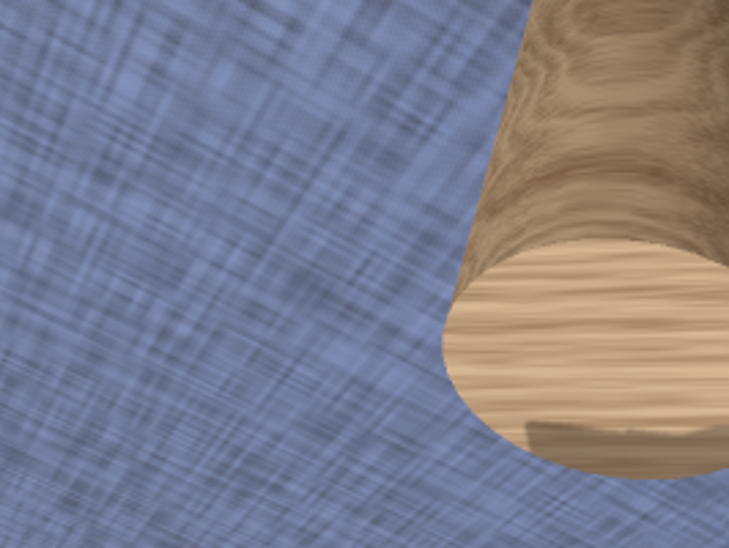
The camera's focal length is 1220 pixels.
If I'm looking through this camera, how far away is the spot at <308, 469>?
270 millimeters

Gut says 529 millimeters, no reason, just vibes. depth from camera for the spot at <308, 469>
270 millimeters

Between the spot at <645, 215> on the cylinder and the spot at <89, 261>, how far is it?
142 millimeters

